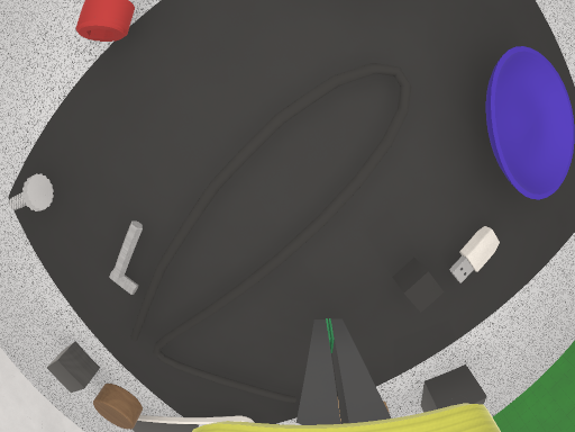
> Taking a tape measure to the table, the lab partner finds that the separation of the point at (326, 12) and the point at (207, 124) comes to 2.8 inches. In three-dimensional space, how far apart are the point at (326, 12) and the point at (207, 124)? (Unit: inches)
2.8 inches
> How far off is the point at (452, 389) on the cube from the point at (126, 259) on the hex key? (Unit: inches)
8.3 inches
